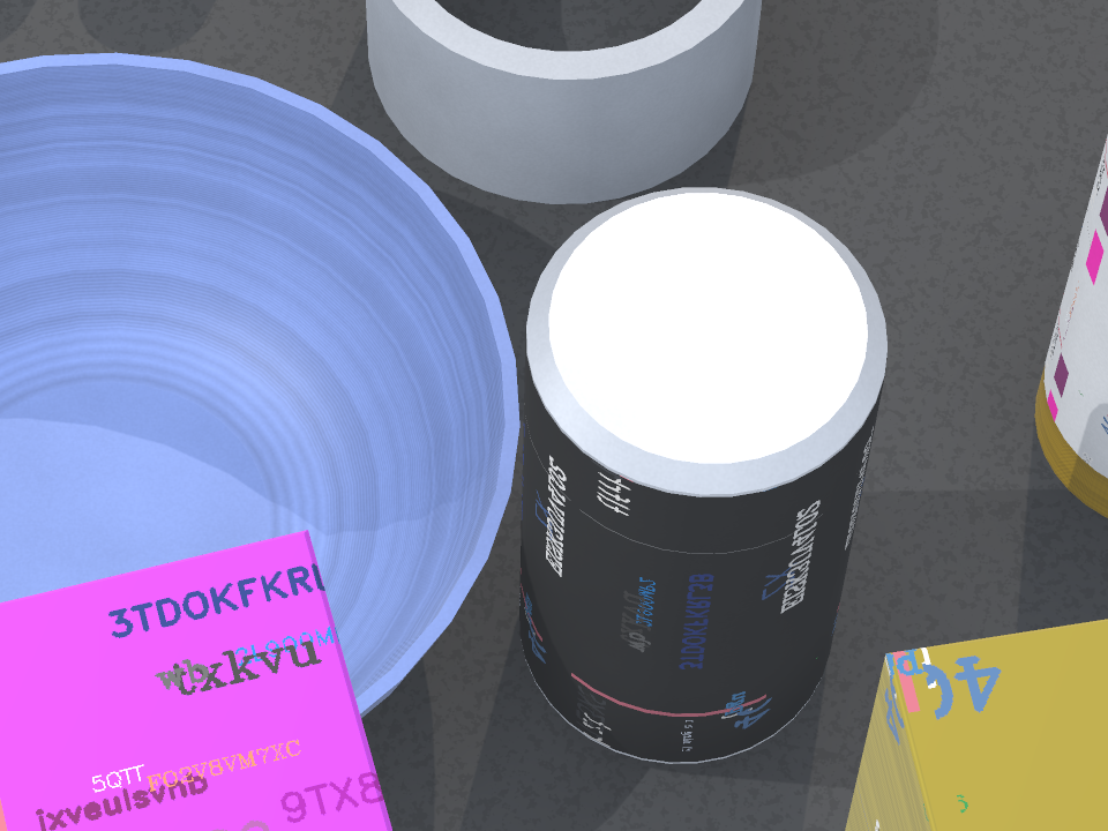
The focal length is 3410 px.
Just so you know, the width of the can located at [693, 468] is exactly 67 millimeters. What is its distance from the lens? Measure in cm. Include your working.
Physical size ≈ 6.7 cm (from the question)
Endpoints: (523, 471), (864, 479)
Size in pixels = √((864 − 523)² + (479 − 471)²) = 341 px
Depth = focal length × physical size / size in pixels = 3410 × 6.7 / 341 = 67.0 cm
